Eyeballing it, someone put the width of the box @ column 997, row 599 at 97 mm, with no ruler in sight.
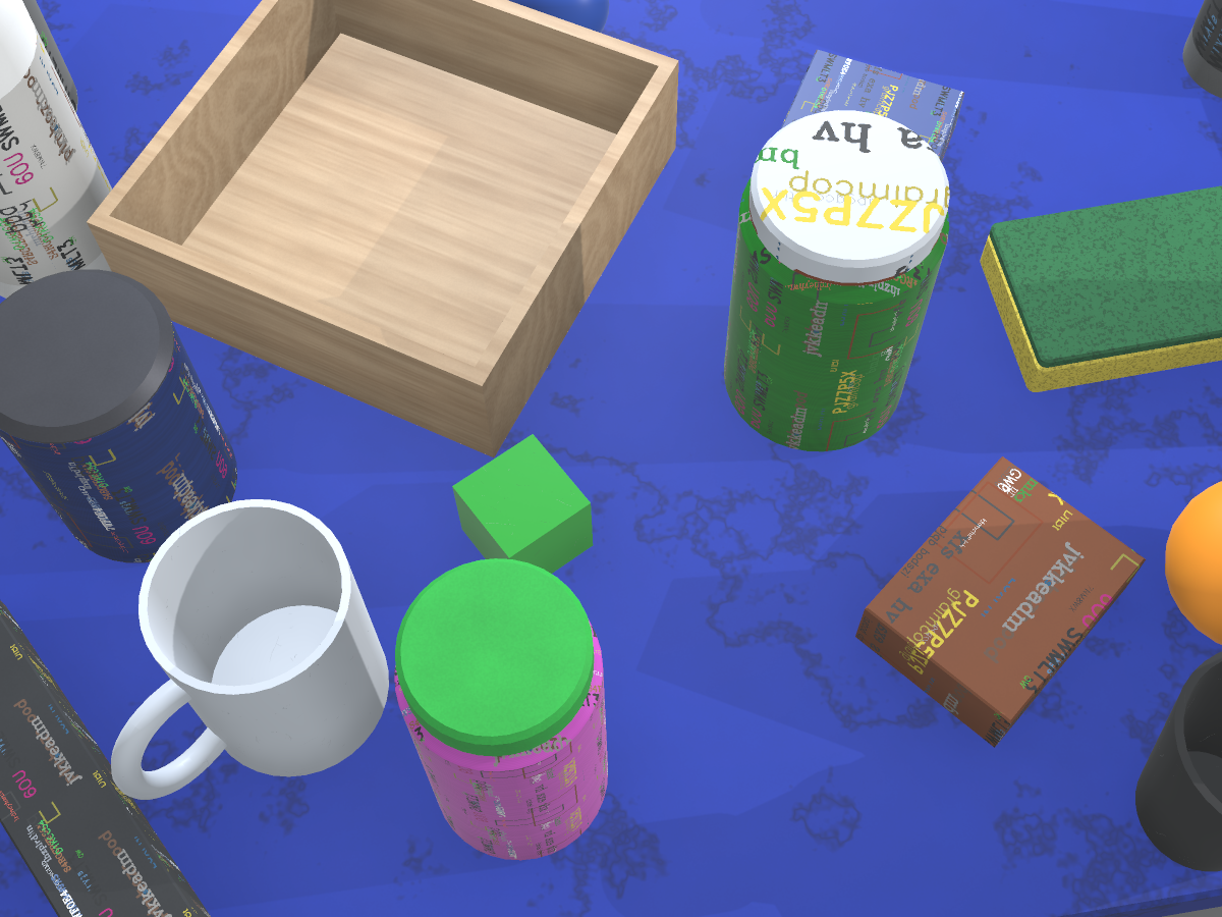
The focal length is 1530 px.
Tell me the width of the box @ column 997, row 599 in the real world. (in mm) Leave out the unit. 93
